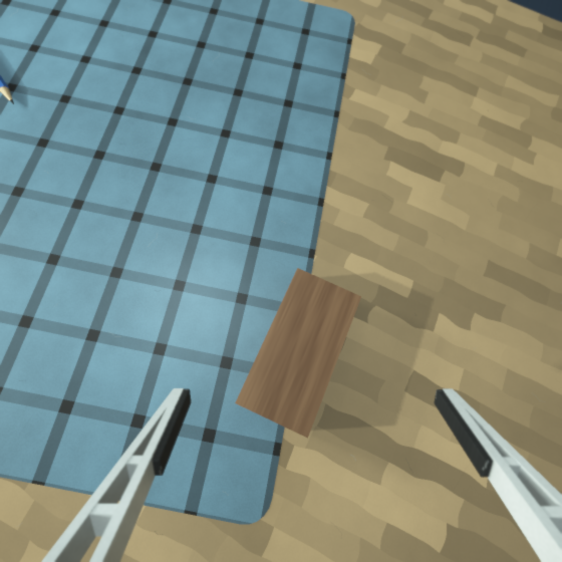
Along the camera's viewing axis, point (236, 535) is 7 inches out.
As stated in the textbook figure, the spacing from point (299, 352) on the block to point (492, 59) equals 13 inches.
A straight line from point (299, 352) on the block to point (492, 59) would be 13 inches long.
